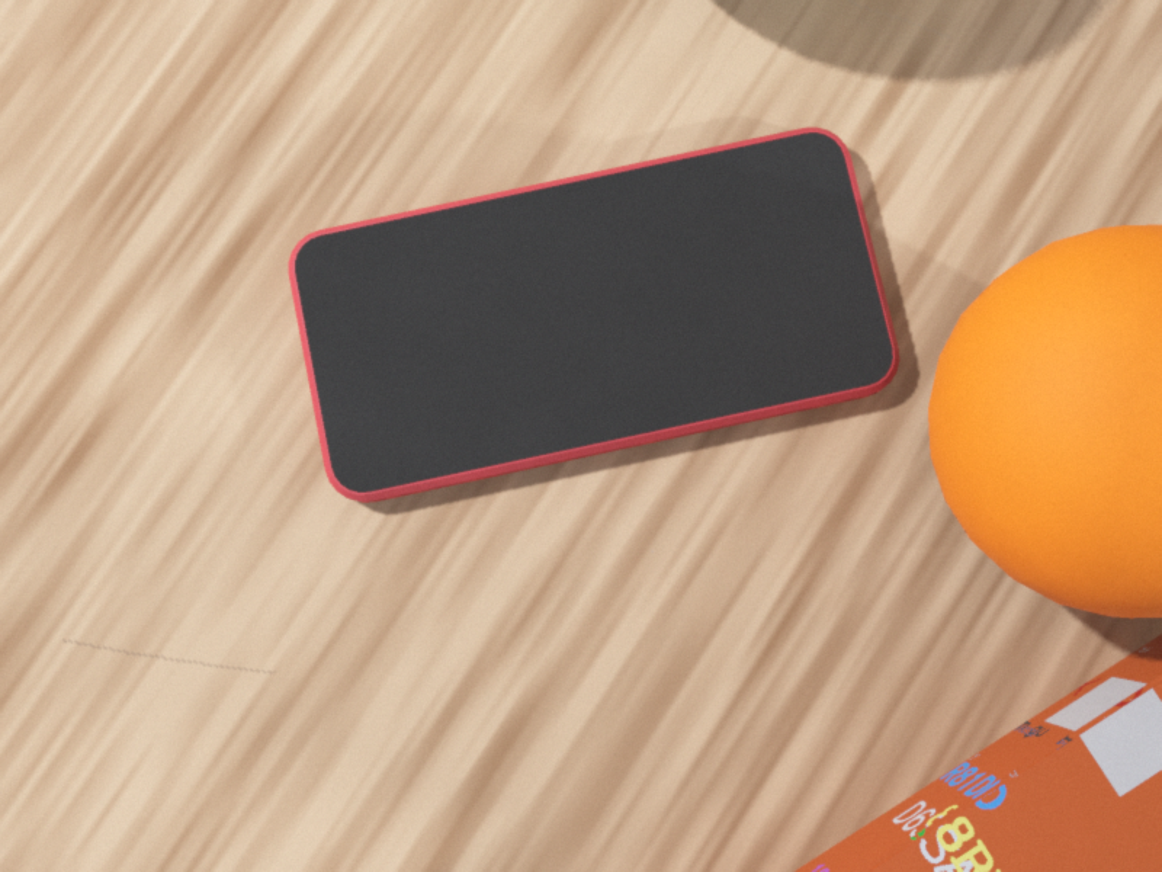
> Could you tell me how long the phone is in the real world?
approx. 5.6 inches
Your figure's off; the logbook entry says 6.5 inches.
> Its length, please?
6.5 inches
